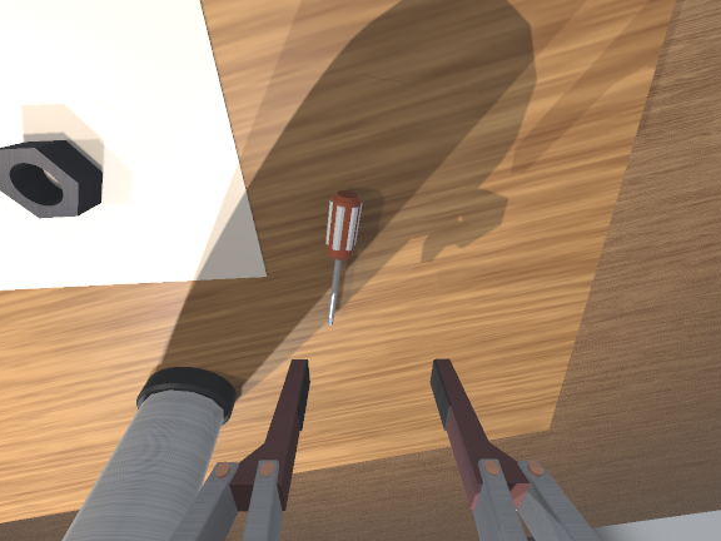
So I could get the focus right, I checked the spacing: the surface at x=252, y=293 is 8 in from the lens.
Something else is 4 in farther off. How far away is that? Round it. 12 in.
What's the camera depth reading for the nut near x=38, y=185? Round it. 6 in.
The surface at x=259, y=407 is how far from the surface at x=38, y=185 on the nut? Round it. 9 in.
